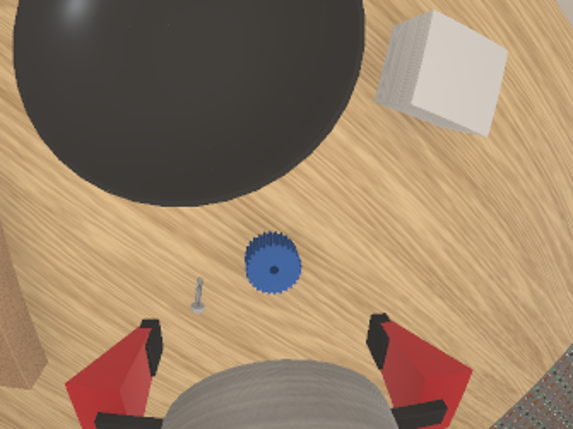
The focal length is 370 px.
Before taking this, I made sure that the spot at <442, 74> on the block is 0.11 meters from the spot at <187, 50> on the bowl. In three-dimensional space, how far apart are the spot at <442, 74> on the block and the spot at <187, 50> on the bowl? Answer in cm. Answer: I get 11 cm.
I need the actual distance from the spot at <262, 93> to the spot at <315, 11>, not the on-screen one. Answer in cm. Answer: I get 4.4 cm.
